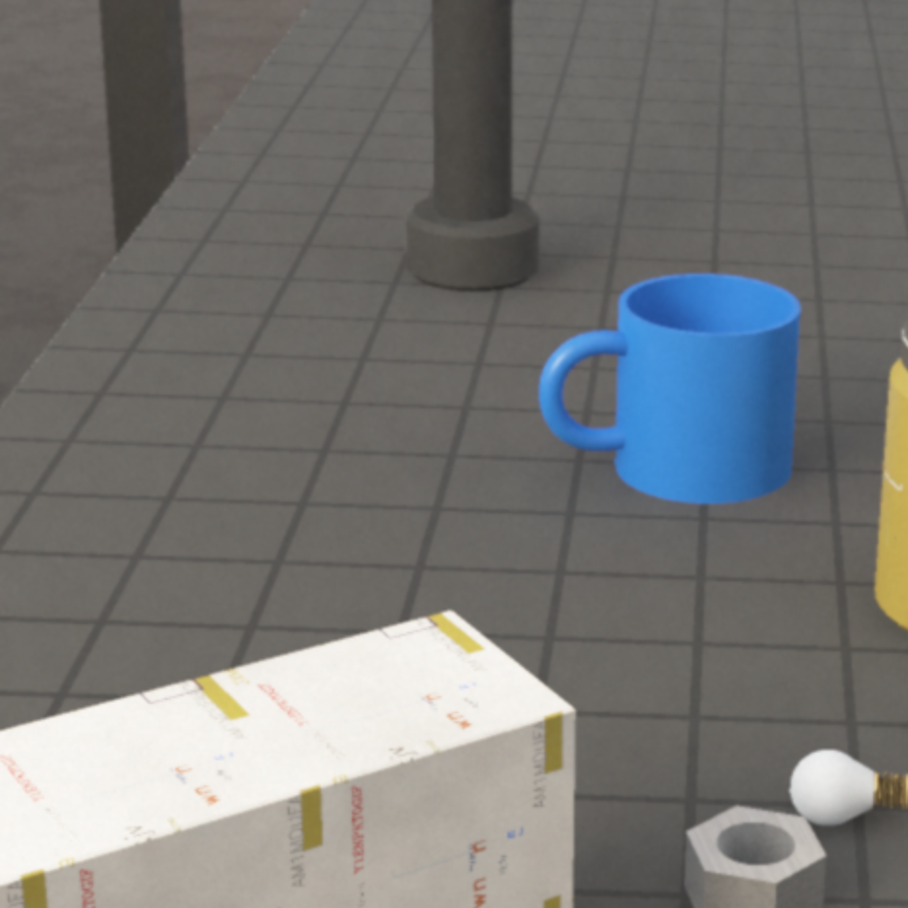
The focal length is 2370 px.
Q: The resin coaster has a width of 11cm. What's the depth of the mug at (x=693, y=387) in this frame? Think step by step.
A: True size ≈ 10.7 cm
Endpoints: (541, 380), (794, 393)
Apparent size = √((794 - 541)² + (393 - 380)²) = 253 px
Depth = focal length × true size / apparent size = 2370 × 10.7 / 253 = 100.2 cm
